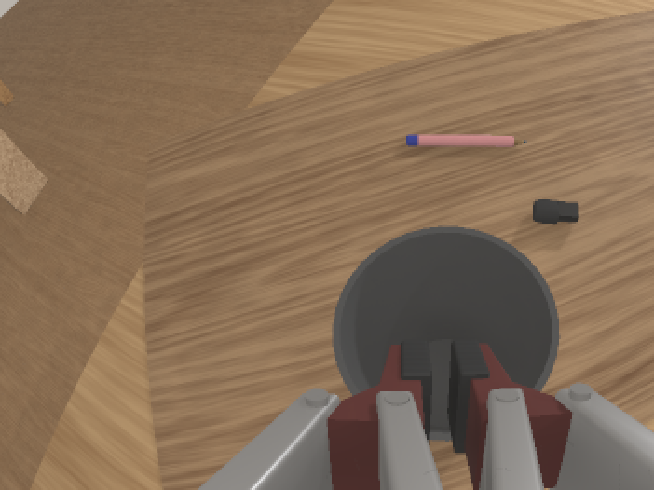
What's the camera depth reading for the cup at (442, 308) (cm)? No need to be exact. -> 24
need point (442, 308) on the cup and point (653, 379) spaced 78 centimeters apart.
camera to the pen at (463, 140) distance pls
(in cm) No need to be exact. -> 34
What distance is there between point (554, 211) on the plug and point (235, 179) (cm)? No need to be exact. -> 25
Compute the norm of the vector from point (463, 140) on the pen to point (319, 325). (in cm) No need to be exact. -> 18
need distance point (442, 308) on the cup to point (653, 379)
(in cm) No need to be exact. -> 15
